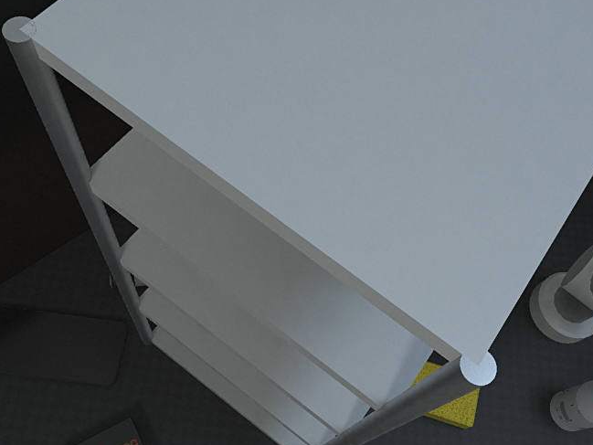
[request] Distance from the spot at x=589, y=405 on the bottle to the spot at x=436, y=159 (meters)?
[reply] ~0.563 m
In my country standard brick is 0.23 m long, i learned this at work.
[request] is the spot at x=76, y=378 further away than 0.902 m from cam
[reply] No
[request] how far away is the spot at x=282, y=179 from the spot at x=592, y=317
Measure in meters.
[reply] ~0.68 m
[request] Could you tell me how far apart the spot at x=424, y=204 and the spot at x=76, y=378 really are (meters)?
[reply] ~0.594 m
